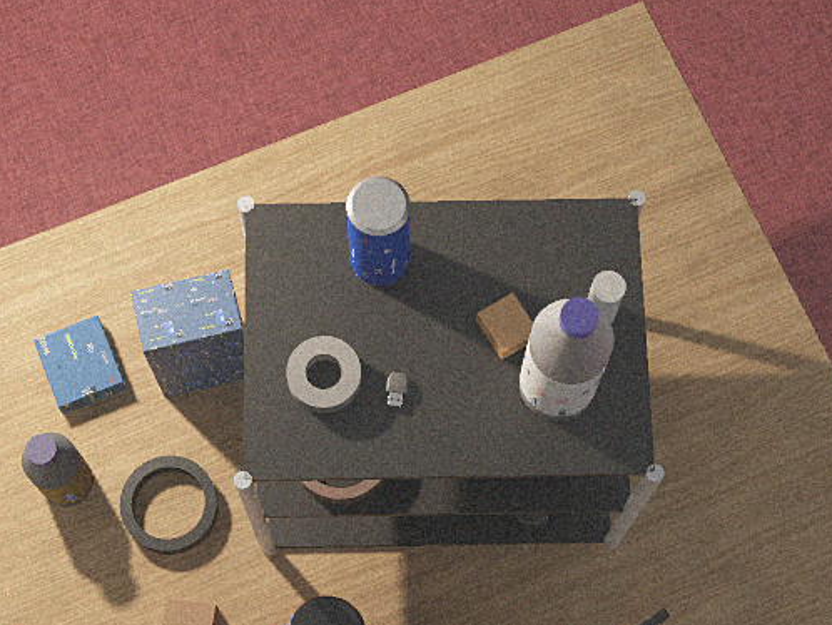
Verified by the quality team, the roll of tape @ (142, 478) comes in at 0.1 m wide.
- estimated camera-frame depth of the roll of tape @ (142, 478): 1.8 m
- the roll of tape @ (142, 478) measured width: 0.1 m
